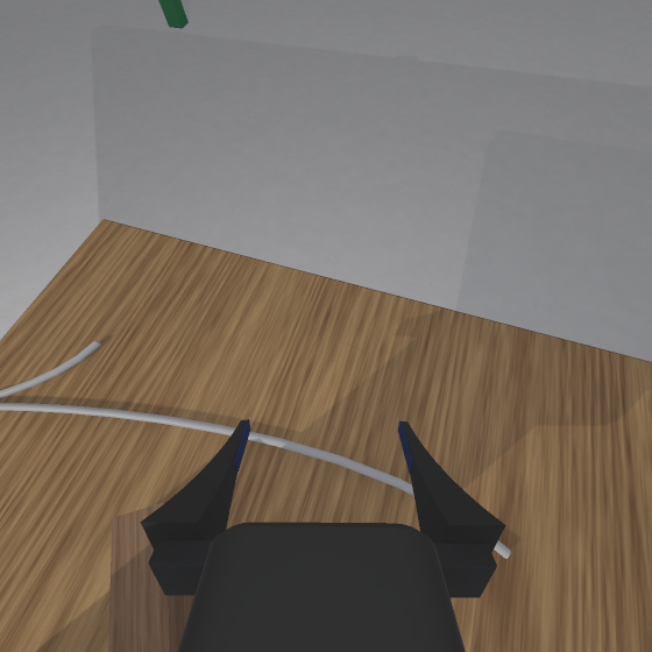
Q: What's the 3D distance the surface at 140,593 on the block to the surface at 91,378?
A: 4.8in.
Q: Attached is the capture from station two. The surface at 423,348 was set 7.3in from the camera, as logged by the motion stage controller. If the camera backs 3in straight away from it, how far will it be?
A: 10.3in.
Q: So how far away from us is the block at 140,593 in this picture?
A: 4.7in.
